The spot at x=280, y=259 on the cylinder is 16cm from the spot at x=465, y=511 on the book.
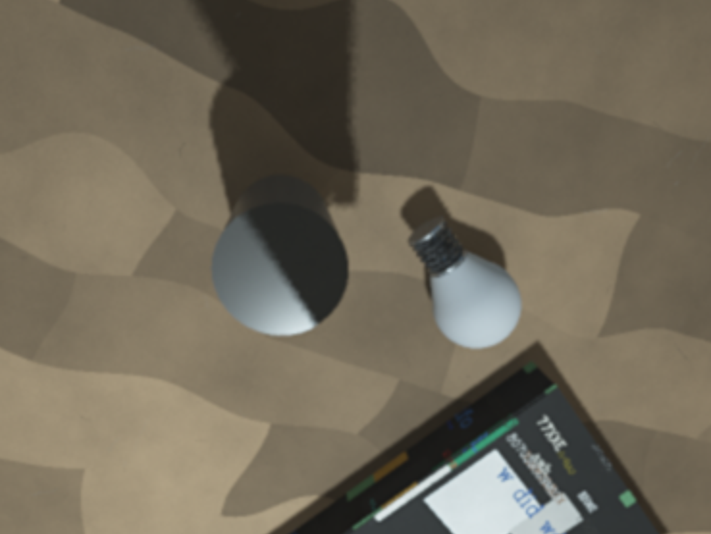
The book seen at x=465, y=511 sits 25.7cm from the camera.
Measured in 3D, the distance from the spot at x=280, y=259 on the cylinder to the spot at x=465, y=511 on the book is 16cm.
